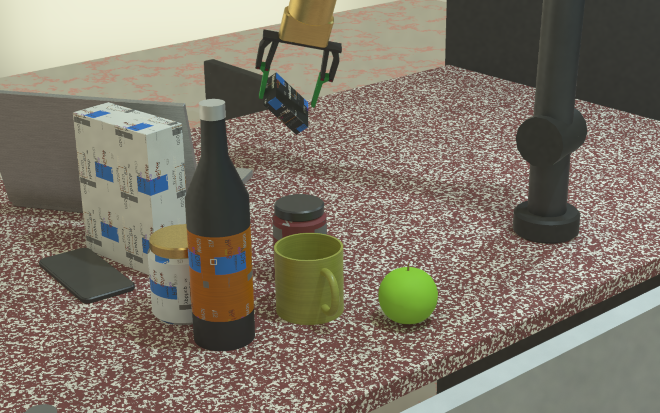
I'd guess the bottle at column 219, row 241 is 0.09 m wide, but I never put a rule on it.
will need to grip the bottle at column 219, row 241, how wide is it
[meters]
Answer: 0.07
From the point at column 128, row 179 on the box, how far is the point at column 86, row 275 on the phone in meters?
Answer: 0.15
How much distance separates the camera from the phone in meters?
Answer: 1.56
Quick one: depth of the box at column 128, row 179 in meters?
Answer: 1.54
